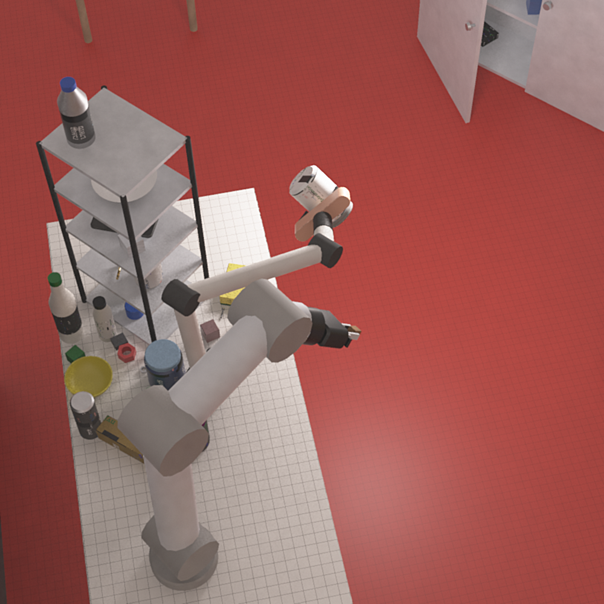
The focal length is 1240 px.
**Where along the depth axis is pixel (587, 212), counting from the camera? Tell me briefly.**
About 13 ft.

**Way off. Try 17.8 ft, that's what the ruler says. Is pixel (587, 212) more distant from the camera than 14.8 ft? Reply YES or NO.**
YES.

